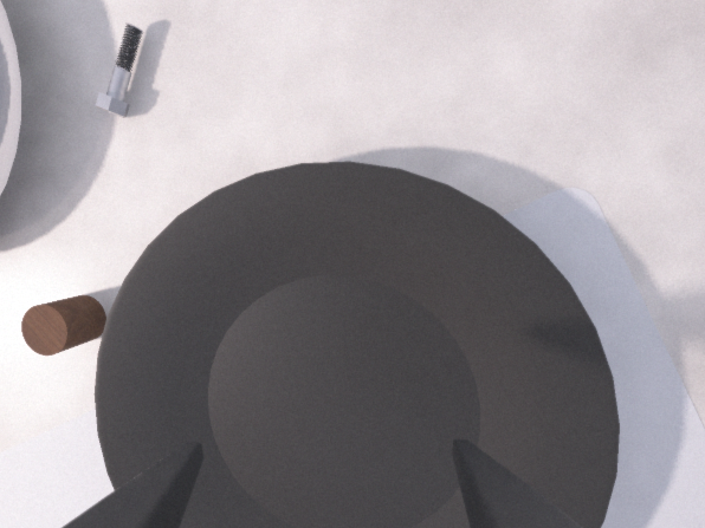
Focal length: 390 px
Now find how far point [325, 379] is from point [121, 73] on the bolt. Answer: 7 inches
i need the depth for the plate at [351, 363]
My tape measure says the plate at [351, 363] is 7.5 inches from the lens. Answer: 7.5 inches
